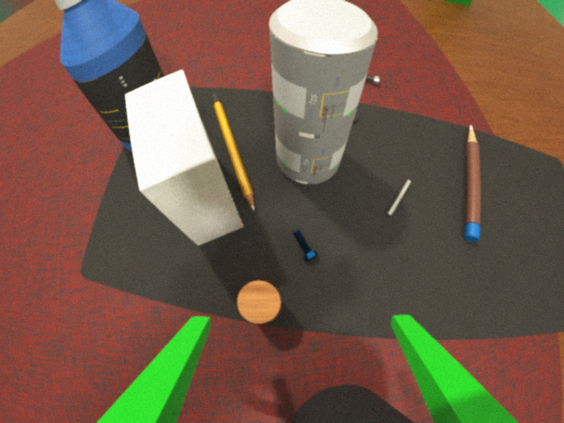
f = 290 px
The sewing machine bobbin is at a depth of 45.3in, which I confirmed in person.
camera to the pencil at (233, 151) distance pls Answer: Its depth is about 9.2in.
